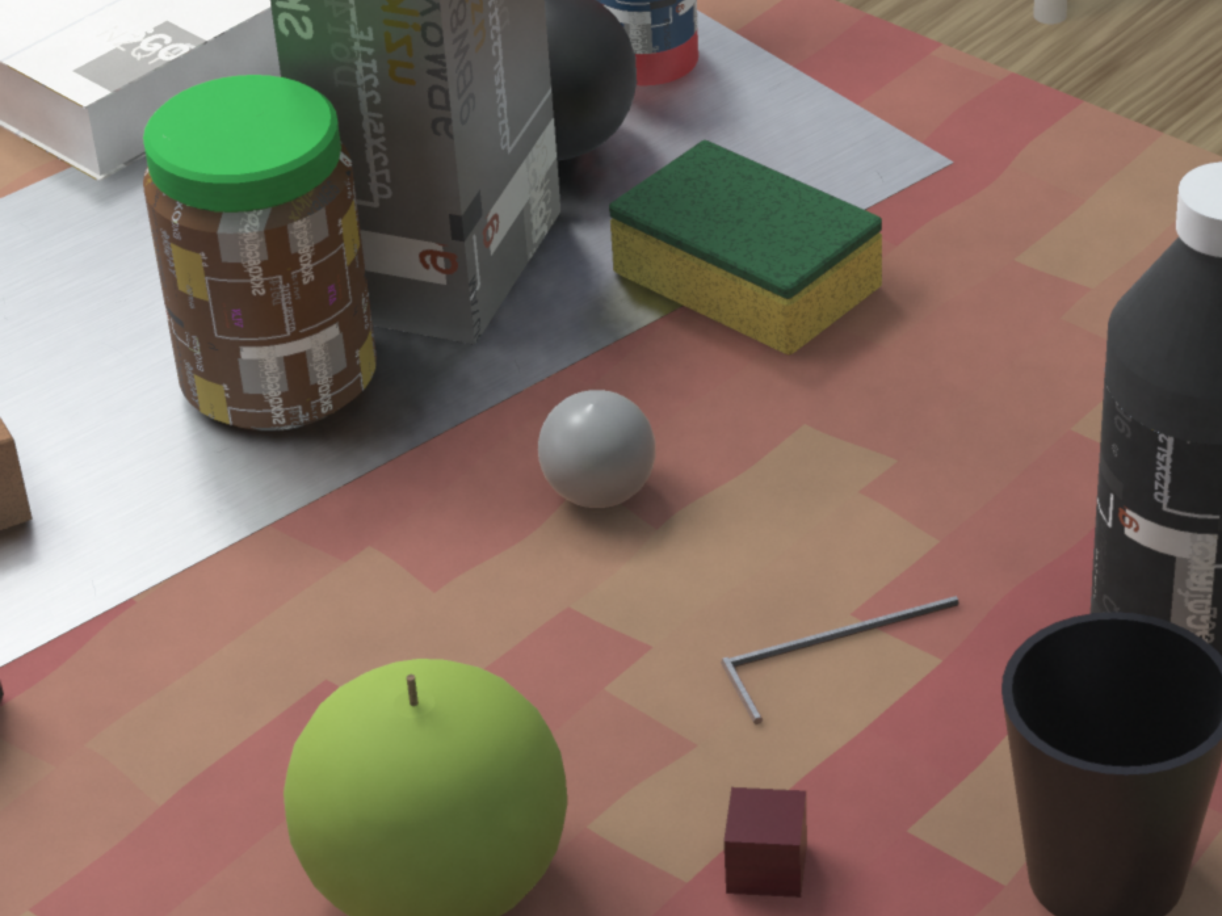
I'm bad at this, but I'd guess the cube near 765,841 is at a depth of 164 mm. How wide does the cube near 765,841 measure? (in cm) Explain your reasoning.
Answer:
Distance from the camera ≈ 91.8 cm
Edges: (723, 840), (806, 844)
Size in the image = √((806 - 723)² + (844 - 840)²) = 83 px
Focal length ≈ 3140 px
True size = distance from the camera × size in the image / focal length = 91.8 × 83 / 3140 = 2.4 cm
